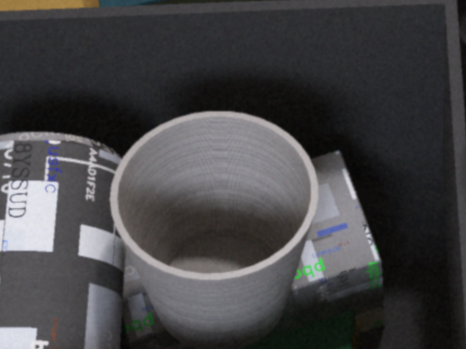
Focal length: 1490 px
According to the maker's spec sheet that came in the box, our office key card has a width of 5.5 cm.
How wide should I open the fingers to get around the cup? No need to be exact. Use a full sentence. Edge to edge, the cup spans 8 cm.
